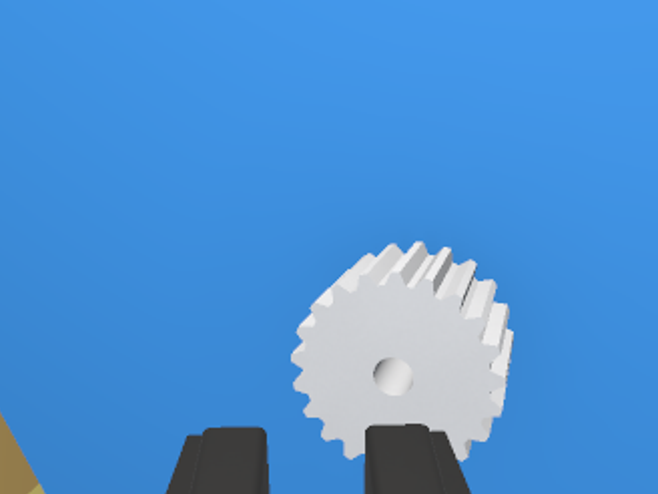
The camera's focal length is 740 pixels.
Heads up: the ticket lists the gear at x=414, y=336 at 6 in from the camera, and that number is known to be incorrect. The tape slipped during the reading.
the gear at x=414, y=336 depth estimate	4.9 in.
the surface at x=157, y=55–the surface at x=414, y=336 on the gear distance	3.1 in.
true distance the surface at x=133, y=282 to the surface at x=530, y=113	3.6 in.
